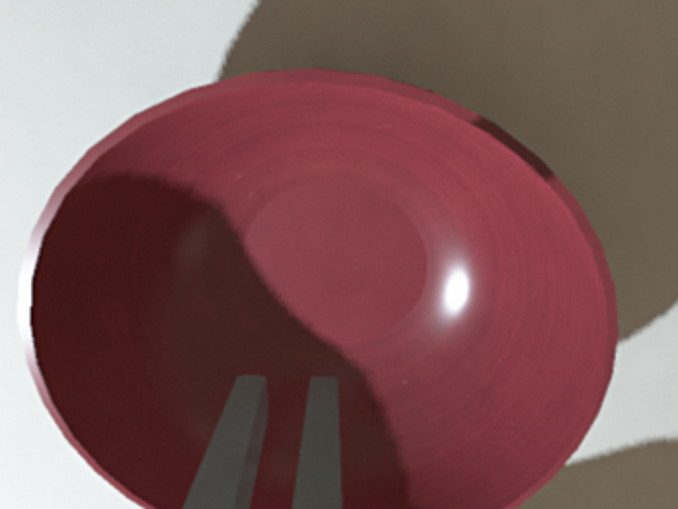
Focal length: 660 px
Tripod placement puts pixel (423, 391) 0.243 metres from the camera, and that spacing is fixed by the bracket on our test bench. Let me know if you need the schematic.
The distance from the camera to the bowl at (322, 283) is 0.237 metres.
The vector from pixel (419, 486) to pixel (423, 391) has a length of 0.034 metres.
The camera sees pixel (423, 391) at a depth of 0.243 metres.
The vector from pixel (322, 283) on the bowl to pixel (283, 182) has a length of 0.04 metres.
